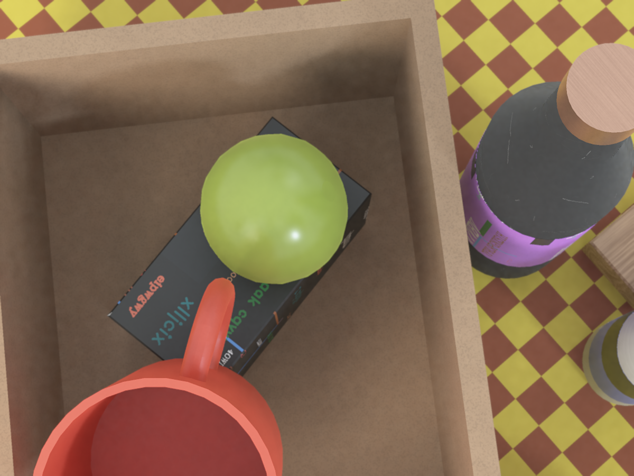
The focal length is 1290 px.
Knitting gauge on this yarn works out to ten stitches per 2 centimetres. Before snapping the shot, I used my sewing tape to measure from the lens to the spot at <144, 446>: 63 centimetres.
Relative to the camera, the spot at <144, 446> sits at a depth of 63 centimetres.
